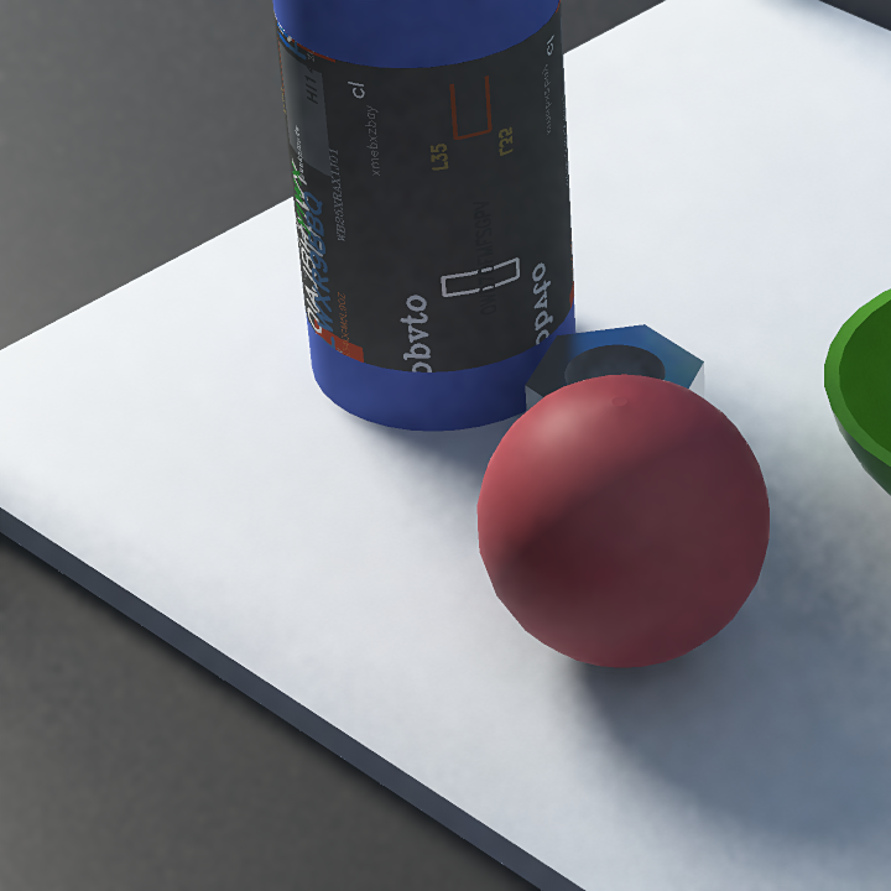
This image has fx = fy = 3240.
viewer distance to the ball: 576 millimetres
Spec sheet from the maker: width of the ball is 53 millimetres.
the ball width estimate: 53 millimetres
